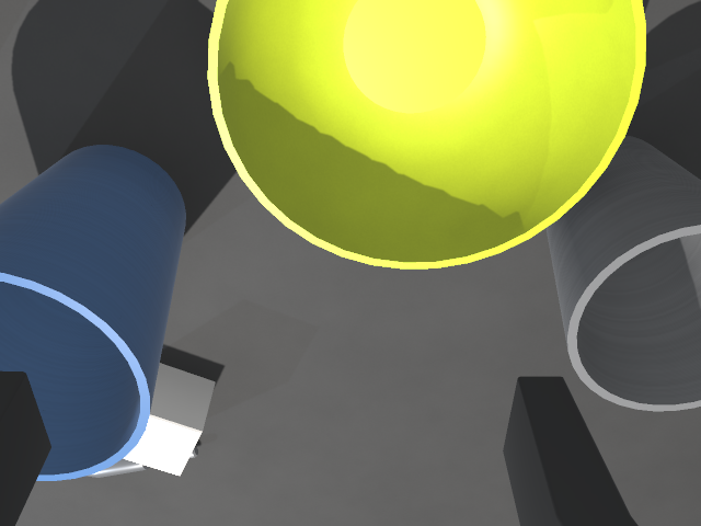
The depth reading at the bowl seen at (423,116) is 27.1 centimeters.
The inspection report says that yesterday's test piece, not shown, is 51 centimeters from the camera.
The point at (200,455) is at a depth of 38.8 centimeters.
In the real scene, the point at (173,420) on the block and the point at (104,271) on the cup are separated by 13.6 centimeters, point to point.
